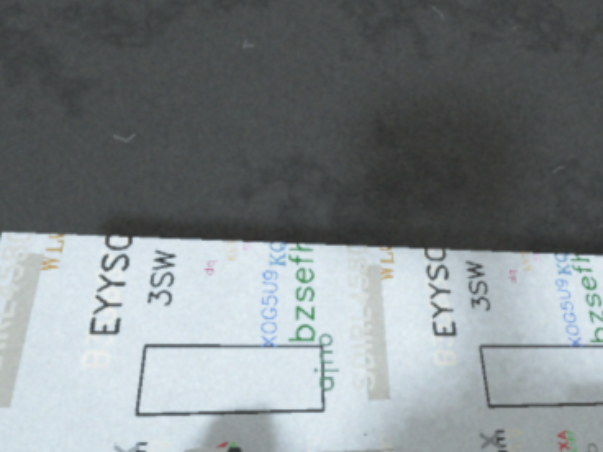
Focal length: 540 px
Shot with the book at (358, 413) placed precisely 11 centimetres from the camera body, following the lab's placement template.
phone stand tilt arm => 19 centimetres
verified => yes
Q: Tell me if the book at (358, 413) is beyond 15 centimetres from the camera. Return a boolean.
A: false
